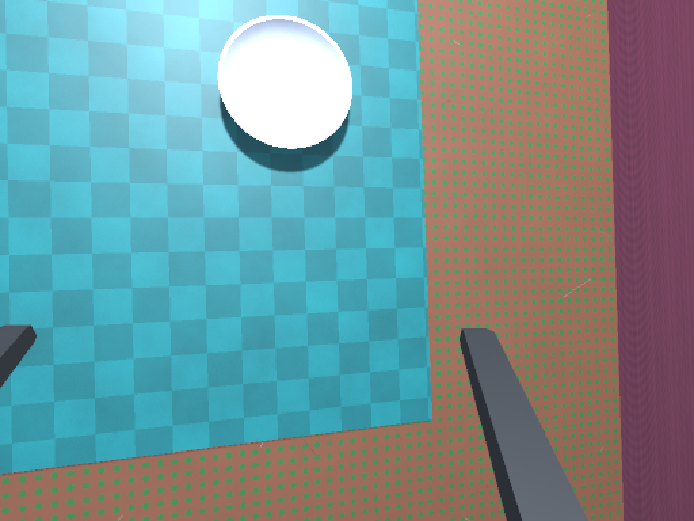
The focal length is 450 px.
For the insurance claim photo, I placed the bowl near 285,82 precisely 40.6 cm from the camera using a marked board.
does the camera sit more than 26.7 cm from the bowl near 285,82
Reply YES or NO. YES.
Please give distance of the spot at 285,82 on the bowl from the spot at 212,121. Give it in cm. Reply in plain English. A straight line from the spot at 285,82 on the bowl to the spot at 212,121 would be 7.5 cm long.
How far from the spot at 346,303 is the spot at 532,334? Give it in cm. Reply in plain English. The 3D distance between the spot at 532,334 and the spot at 346,303 comes to 20.5 cm.
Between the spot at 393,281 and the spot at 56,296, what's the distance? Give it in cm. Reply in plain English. In the real scene, the spot at 393,281 and the spot at 56,296 are separated by 28.6 cm, point to point.
